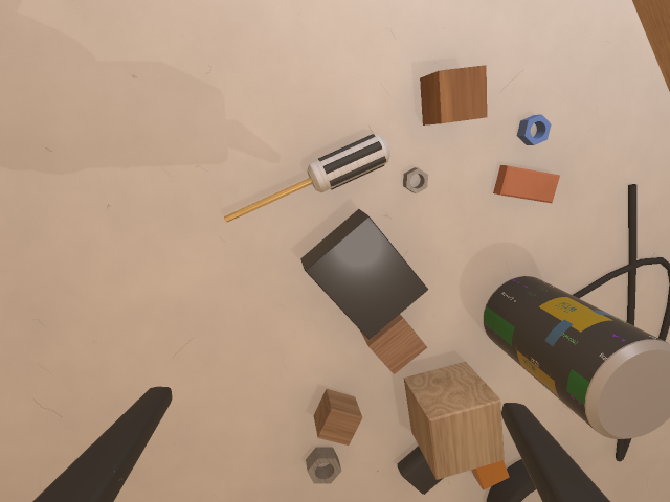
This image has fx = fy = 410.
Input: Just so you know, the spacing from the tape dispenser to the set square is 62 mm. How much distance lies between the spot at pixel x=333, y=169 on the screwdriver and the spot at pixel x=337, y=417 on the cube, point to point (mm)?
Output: About 188 mm.
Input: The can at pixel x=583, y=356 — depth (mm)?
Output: About 240 mm.
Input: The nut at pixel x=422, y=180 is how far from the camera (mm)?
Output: About 300 mm.
